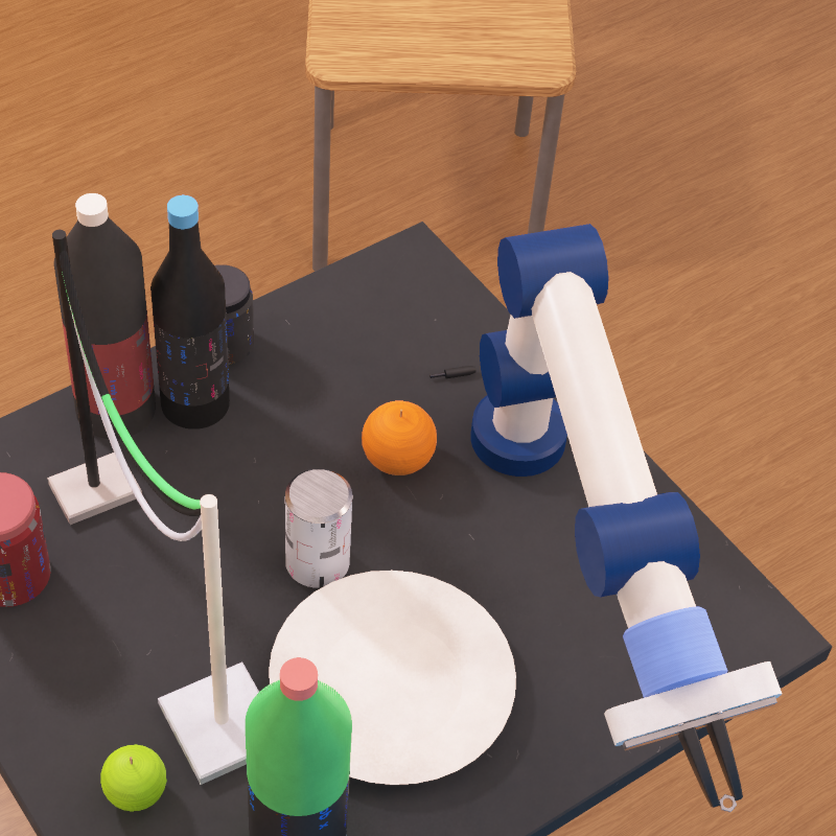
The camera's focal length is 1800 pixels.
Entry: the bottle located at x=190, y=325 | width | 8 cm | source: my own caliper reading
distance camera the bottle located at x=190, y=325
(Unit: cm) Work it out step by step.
Real size ≈ 8.0 cm, as given
Edge pixels: (152, 315), (224, 309)
Size in pixels = √((224 - 152)² + (315 - 309)²) = 72 px
Distance = focal length × real size / size in pixels = 1800 × 8.0 / 72 = 200.0 cm
